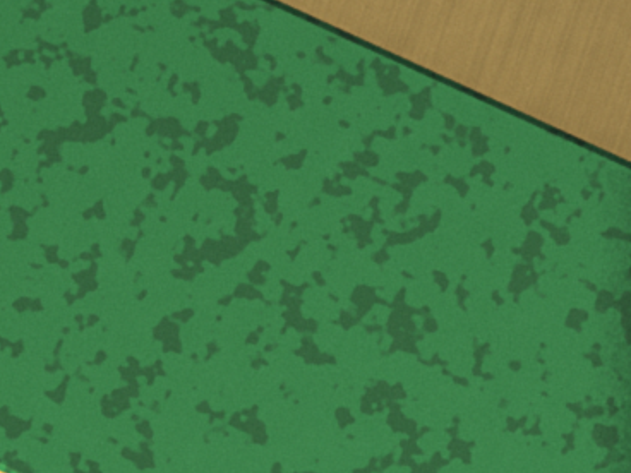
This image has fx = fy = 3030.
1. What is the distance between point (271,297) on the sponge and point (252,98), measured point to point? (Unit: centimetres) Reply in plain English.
Going straight from point (271,297) on the sponge to point (252,98) covers 2.4 centimeters.
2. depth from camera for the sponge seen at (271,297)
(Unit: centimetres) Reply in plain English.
The sponge seen at (271,297) sits 36.8 centimeters from the camera.
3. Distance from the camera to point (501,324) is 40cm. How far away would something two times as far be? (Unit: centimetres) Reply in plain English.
Going by the figure you gave, it's 80 centimeters.
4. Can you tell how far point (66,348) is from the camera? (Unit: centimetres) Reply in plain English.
Measured from the camera, point (66,348) is 40 centimeters away.
